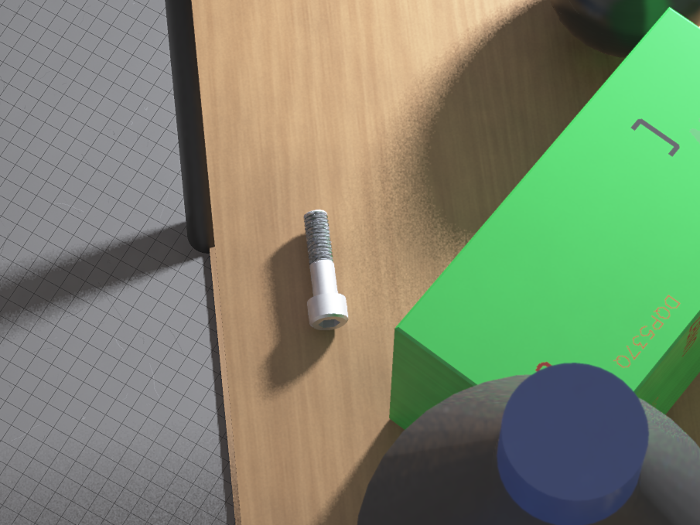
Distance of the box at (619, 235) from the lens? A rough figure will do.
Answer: approximately 35 in
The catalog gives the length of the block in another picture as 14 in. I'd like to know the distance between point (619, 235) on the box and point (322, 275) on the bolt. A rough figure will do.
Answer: approximately 4 in
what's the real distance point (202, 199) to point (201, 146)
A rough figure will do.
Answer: approximately 2 in
